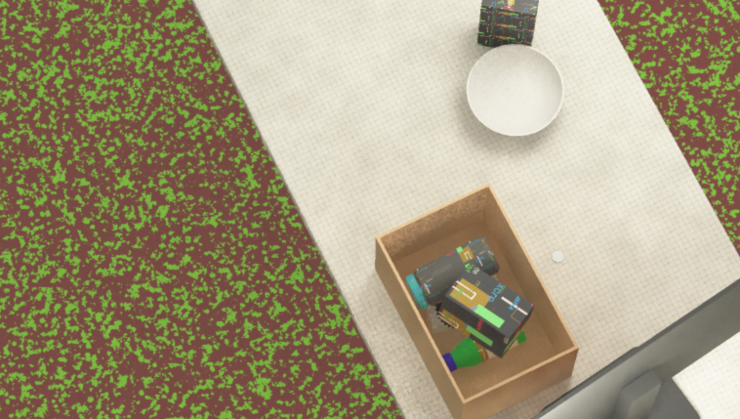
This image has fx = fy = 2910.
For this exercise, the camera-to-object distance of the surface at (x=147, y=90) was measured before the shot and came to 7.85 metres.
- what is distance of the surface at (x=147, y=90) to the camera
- 7.85 metres
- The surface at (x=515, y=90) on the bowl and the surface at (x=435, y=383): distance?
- ~0.7 metres
